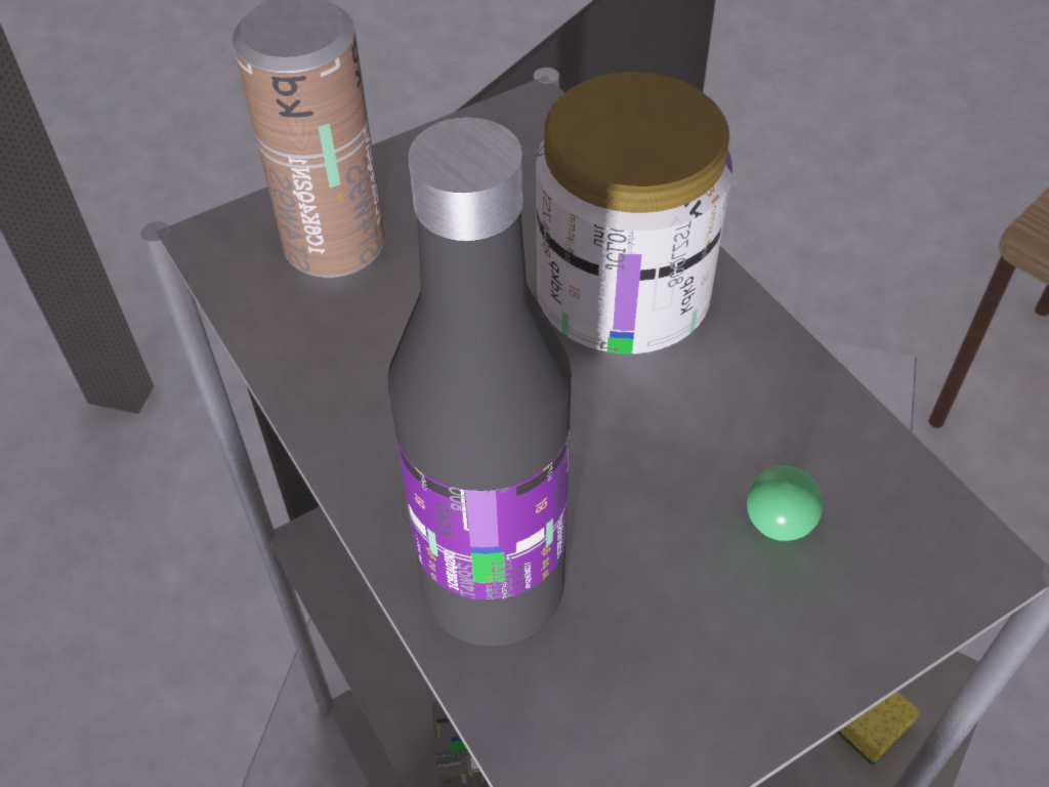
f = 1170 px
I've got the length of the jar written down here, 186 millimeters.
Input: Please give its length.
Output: 186 millimeters.
